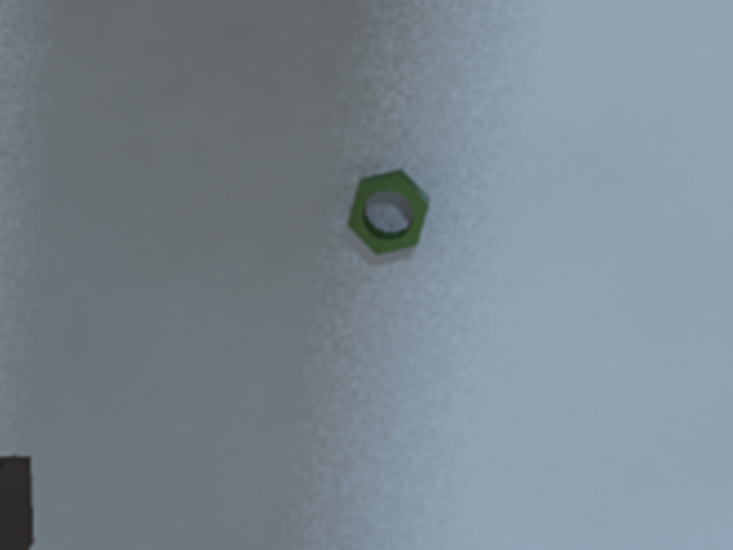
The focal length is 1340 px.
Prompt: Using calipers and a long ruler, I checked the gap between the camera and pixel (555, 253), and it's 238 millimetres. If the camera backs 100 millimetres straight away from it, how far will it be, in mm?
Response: 338 millimetres.

